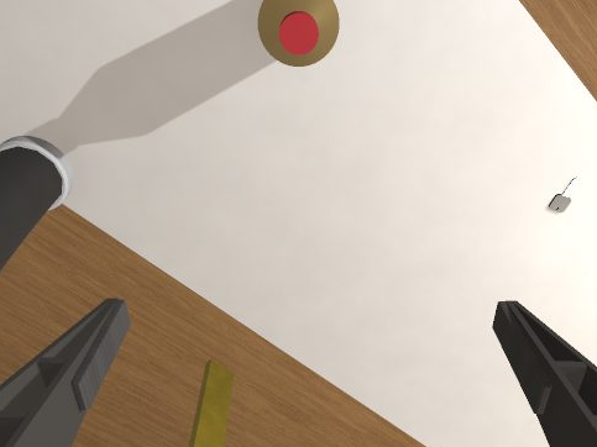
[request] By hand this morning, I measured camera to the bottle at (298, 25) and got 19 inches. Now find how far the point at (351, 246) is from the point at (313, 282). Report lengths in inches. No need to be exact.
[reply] ~4 inches
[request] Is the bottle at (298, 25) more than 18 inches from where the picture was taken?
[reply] yes
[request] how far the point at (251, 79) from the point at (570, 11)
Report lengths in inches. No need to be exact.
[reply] ~55 inches
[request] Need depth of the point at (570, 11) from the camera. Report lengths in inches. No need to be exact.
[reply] ~64 inches
